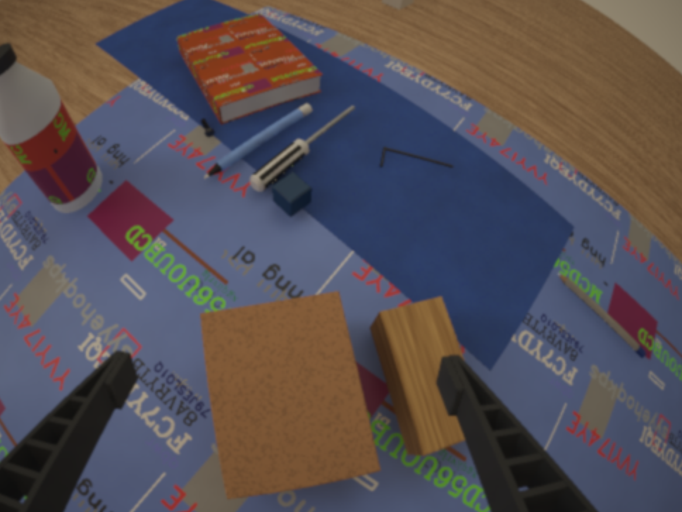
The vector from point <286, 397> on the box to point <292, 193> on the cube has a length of 17.3 centimetres.
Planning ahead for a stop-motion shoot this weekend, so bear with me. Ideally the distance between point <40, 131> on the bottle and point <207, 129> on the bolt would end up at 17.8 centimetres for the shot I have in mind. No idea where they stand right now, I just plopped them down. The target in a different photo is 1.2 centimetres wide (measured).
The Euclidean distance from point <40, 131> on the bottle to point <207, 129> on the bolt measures 17.2 centimetres.
